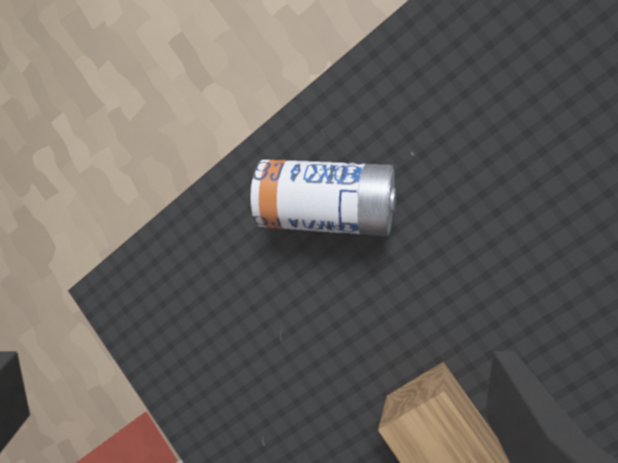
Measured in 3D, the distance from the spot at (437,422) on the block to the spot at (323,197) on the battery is 8.6 cm.
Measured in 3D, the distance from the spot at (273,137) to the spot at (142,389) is 12.9 cm.
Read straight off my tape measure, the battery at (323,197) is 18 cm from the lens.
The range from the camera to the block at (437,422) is 17 cm.
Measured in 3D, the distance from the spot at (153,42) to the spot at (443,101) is 101.9 cm.
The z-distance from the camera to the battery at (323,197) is 18 cm.
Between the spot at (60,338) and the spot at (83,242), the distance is 23.3 cm.
